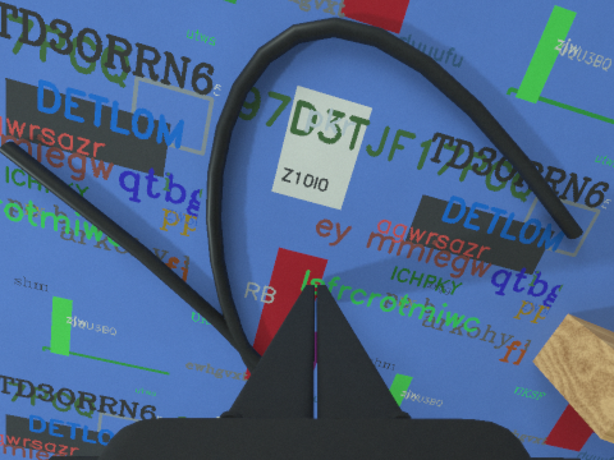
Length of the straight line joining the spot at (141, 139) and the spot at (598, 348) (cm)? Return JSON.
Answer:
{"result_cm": 21}
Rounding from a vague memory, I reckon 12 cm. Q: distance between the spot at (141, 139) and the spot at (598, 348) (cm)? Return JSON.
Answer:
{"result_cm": 21}
